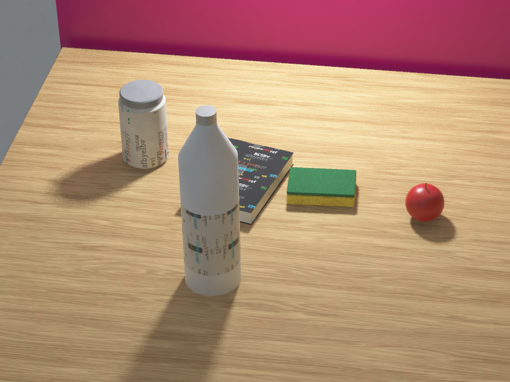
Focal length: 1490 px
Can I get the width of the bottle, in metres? Around 0.09 metres.
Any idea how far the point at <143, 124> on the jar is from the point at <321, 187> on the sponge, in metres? Around 0.32 metres.
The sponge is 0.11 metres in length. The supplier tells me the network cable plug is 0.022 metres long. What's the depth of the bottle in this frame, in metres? Around 2.15 metres.
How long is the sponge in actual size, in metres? 0.11 metres.
